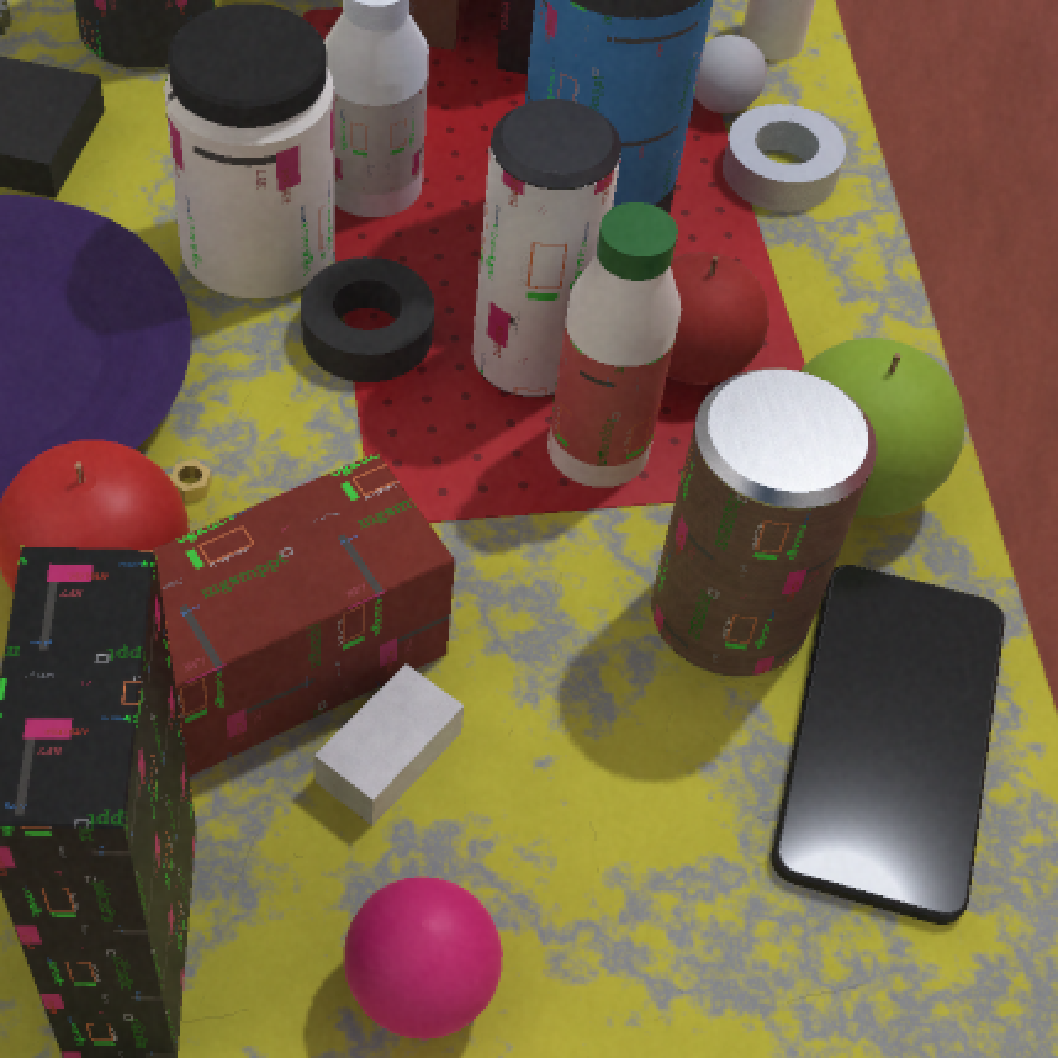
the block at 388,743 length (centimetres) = 5.9
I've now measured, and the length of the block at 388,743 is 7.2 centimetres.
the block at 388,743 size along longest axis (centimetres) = 7.2
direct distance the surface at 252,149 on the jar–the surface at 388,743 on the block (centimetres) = 32.5
